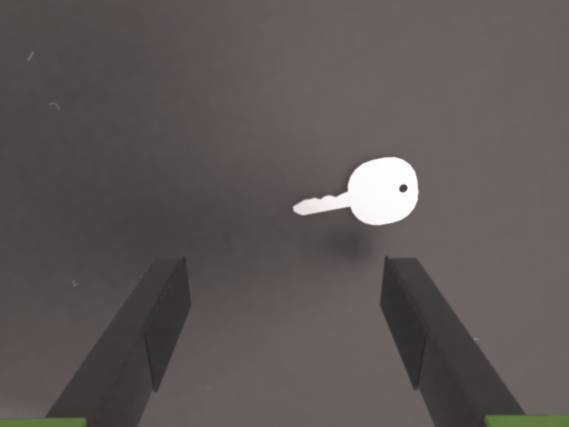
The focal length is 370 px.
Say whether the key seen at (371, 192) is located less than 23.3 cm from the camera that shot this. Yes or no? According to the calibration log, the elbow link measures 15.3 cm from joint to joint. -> Yes.
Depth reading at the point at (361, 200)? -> 14.7 cm, roughly.
